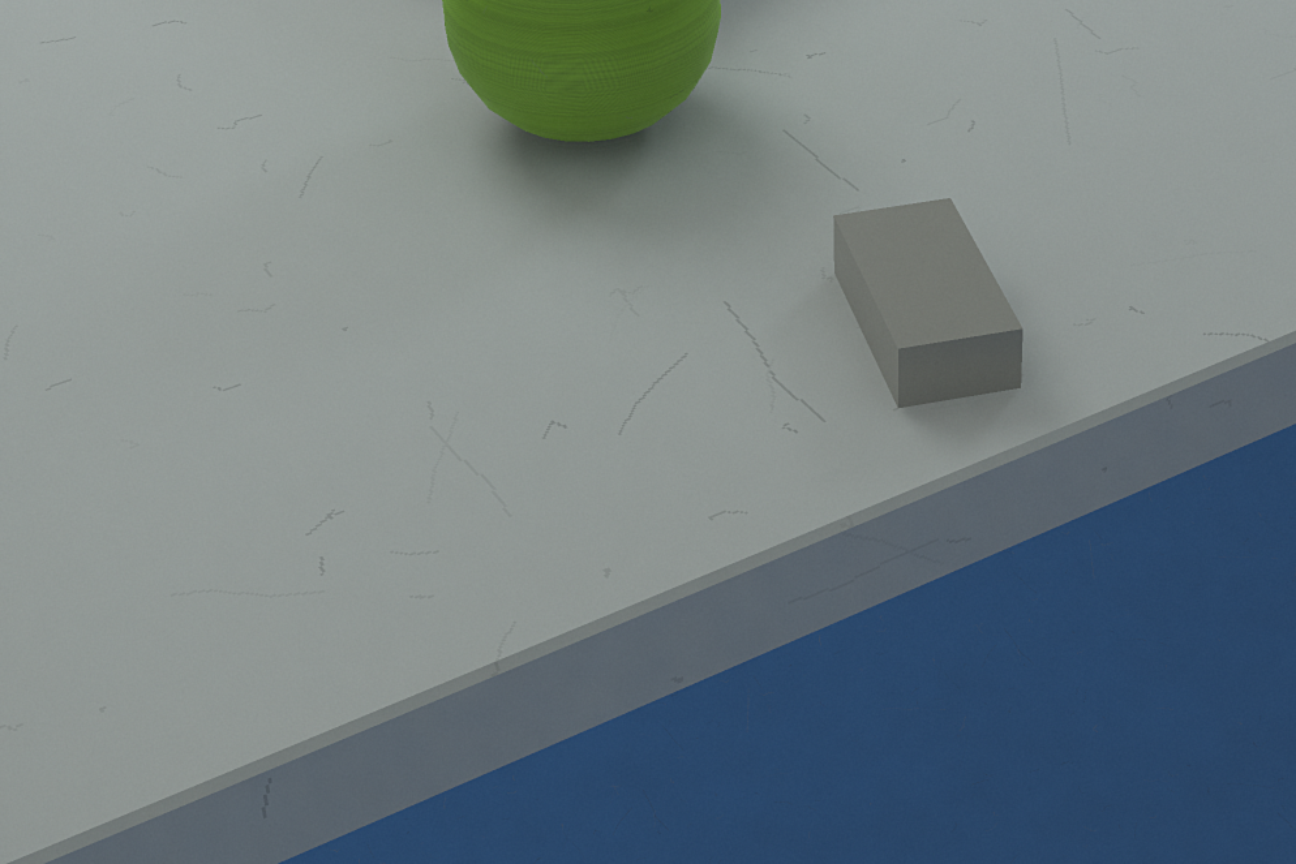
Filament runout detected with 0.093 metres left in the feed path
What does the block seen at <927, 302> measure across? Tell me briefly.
The block seen at <927, 302> has a width of 0.035 metres.

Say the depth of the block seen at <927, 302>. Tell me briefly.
Seen from the camera, the block seen at <927, 302> lies at a depth of 0.681 metres.

